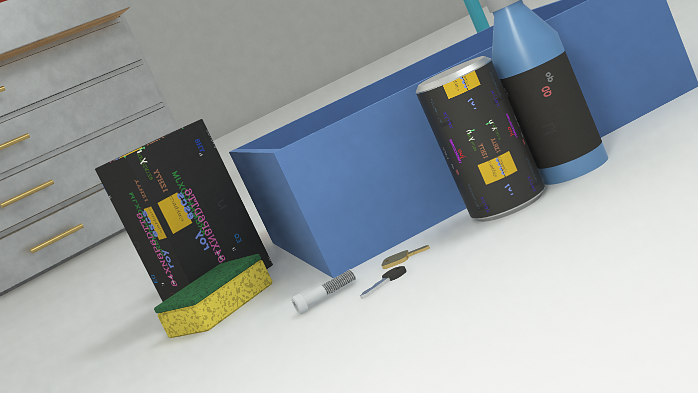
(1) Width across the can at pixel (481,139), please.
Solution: 0.064 meters
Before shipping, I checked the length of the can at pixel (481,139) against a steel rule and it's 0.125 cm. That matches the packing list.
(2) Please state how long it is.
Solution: About 0.125 meters, going by the photo. Is 0.125 cm a typo?
